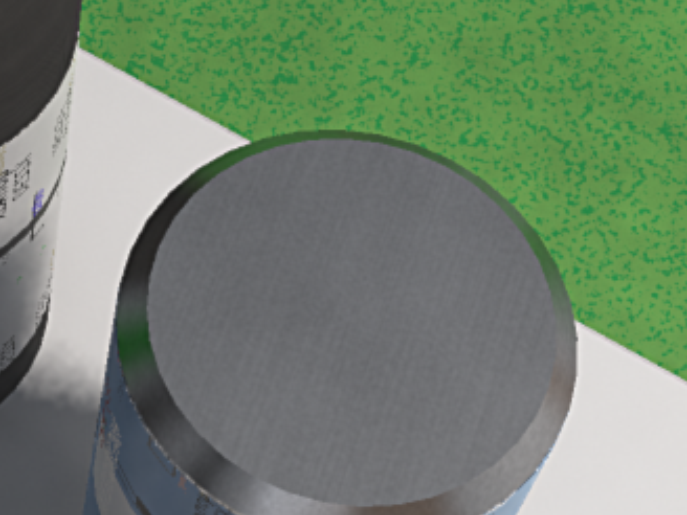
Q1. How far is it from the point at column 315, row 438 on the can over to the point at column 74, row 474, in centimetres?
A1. About 13.4 centimetres

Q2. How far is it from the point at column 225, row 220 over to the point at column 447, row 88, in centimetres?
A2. About 110.6 centimetres

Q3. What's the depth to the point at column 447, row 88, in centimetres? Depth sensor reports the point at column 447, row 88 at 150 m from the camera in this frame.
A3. It looks closer to 146.2 centimetres, so I'd double-check that 150 m.

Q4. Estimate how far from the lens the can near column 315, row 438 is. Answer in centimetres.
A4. About 34.8 centimetres

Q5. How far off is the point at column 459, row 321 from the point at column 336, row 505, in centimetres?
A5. About 3.4 centimetres

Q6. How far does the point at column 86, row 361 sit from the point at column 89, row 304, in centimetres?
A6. About 1.2 centimetres

